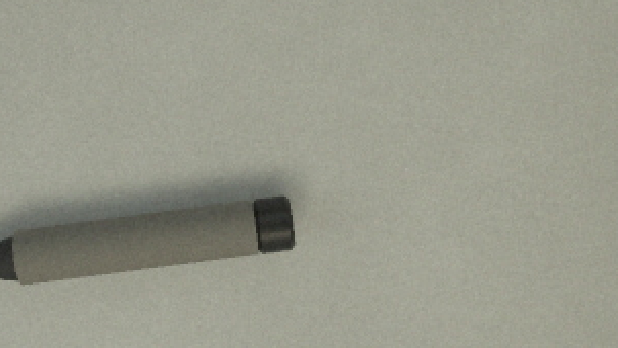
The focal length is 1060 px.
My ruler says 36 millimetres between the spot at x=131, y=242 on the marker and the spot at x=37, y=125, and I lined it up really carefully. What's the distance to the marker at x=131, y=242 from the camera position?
248 millimetres from the camera.
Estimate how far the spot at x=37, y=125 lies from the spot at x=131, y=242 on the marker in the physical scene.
I'll go with the given 36 millimetres.
